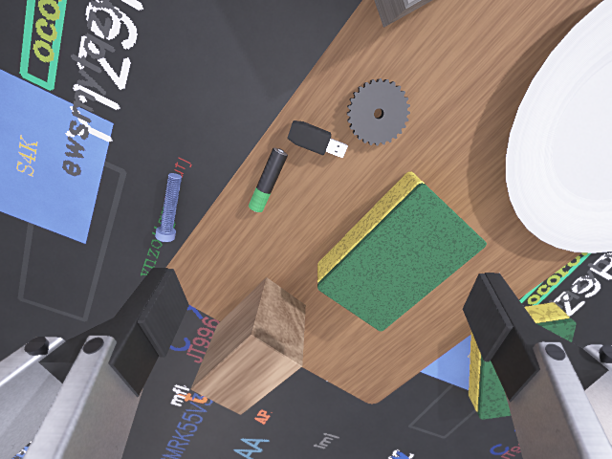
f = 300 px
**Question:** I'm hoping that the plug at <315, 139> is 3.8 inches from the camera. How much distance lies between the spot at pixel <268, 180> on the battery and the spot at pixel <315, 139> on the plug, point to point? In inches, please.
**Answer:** approx. 1.6 inches

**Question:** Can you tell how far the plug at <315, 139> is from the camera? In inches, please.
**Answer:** approx. 7.2 inches

